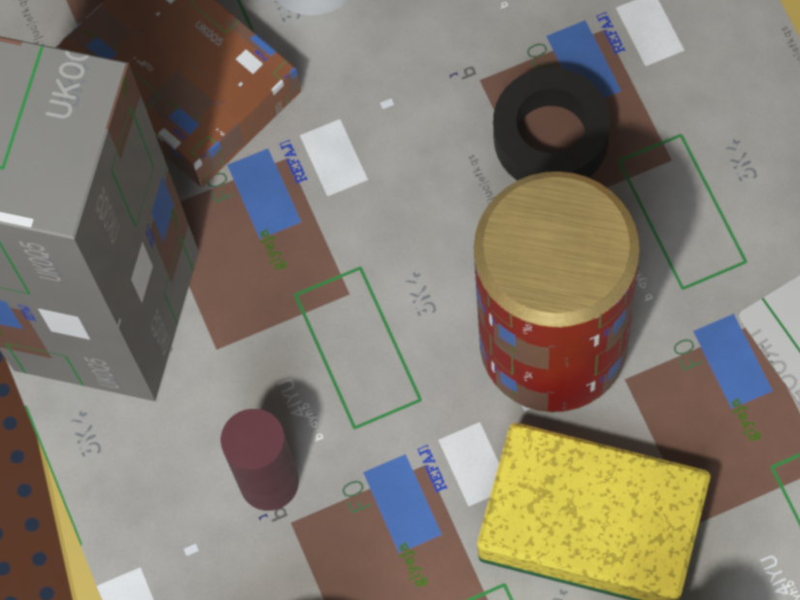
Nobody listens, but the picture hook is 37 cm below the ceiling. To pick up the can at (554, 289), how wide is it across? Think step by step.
Depth ≈ 93.3 cm
Edges: (476, 292), (634, 292)
Size in the image = 634 - 476 = 158 px
Focal length ≈ 2350 px
Real size = depth * size in the image / focal length = 93.3 * 158 / 2350 = 6.3 cm
